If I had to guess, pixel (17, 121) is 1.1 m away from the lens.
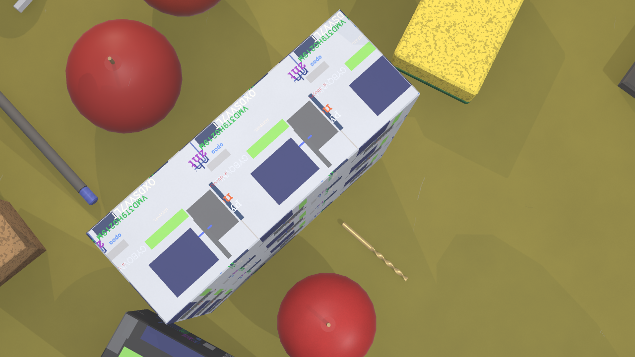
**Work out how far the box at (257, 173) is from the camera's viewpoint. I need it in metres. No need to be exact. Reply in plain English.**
0.42 m or so.

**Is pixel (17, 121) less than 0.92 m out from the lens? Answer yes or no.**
Yes.

